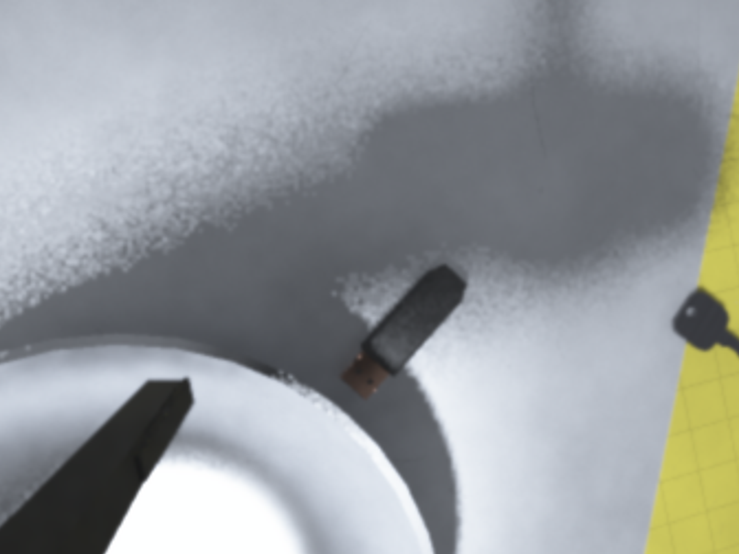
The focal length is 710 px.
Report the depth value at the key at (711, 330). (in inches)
10.1 in
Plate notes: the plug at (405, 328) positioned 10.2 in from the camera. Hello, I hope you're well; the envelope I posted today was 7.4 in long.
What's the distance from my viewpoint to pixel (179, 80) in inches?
10.3 in
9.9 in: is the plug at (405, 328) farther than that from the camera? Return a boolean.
True
